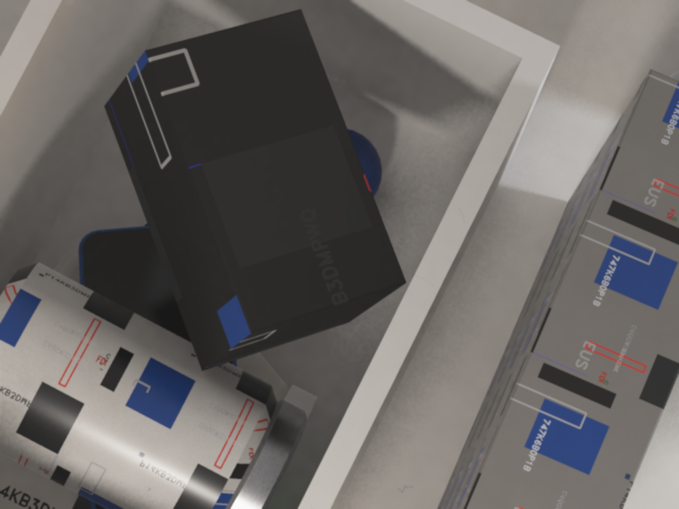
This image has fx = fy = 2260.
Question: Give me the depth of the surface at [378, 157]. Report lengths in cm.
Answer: 109.8 centimeters

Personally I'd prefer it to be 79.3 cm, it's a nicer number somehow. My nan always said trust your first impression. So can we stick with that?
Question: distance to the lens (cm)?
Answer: 109.8 centimeters

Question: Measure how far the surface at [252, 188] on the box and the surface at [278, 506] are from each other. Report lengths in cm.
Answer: 24.9 centimeters

